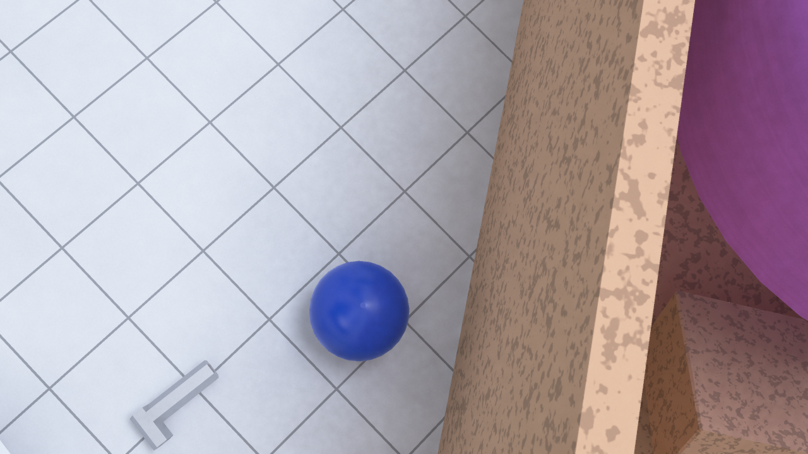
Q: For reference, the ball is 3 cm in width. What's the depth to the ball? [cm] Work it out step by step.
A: True size = 3.0 cm (your figure)
Edge pixels: (323, 346), (394, 275)
Size in pixels = sqrt((394 - 323)^2 + (346 - 275)^2) = 100 px
Focal length ≈ 810 px
Depth = focal length * true size / size in pixels = 810 * 3.0 / 100 = 24.3 cm
